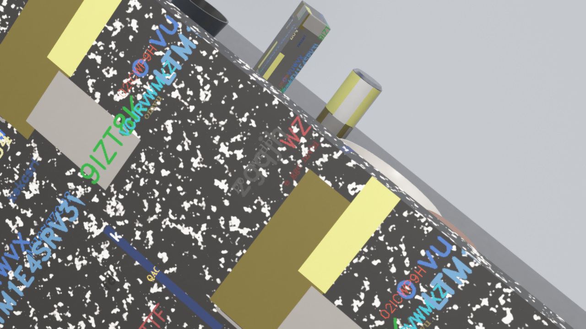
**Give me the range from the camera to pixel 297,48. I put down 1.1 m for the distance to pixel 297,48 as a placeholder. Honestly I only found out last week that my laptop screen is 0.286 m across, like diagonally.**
1.151 m

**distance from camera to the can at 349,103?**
1.335 m

